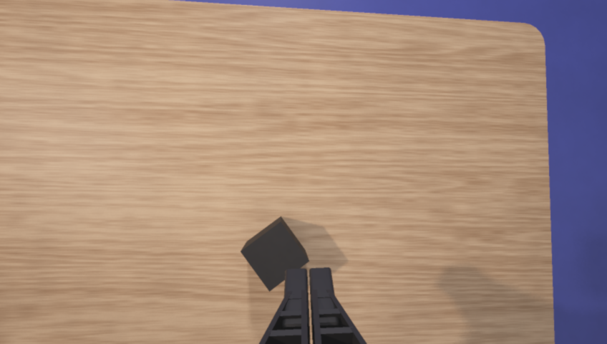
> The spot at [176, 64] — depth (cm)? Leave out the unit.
19.8
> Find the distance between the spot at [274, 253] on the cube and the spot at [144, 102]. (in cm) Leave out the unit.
14.1
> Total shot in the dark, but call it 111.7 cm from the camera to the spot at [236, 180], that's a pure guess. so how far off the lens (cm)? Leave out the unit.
19.7
